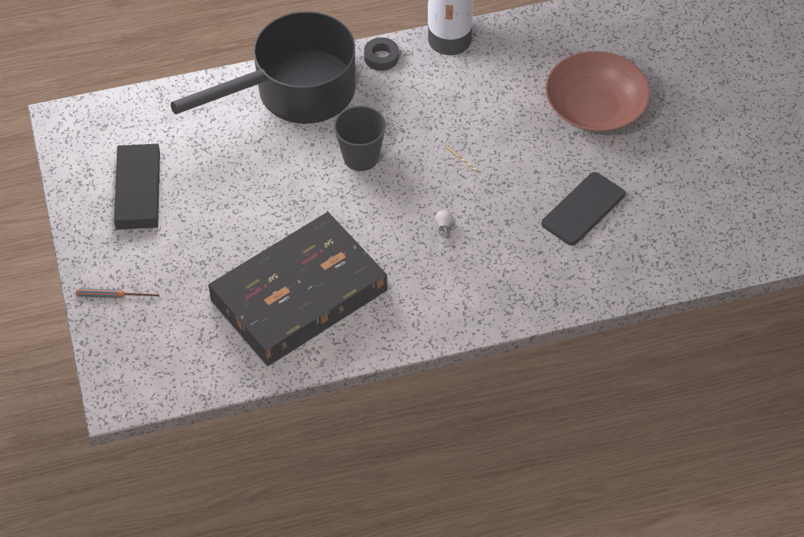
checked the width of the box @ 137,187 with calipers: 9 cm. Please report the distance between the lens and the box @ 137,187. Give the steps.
True size = 9.0 cm (from the question)
Endpoints: (116, 185), (159, 187)
Size in the image = sqrt((159 - 116)^2 + (187 - 185)^2) = 43 px
Focal length: about 1790 px
Distance = focal length * true size / size in the image = 1790 * 9.0 / 43 = 374.7 cm
